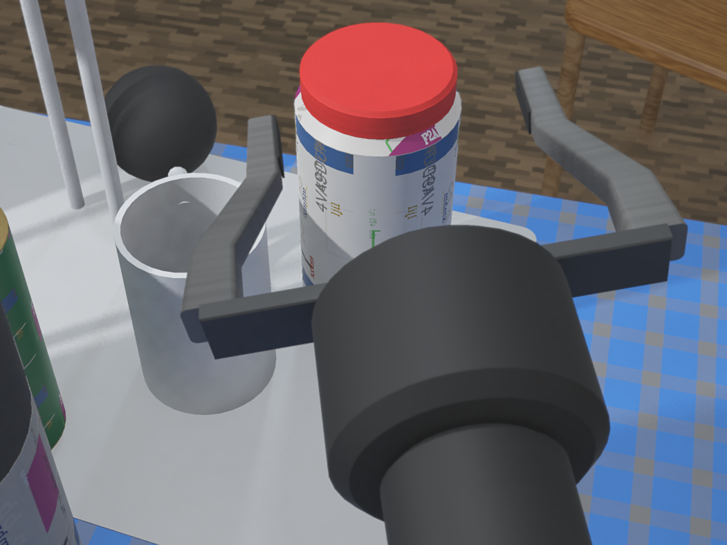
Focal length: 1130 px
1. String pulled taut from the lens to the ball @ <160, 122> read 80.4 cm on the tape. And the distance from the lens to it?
80.4 cm.
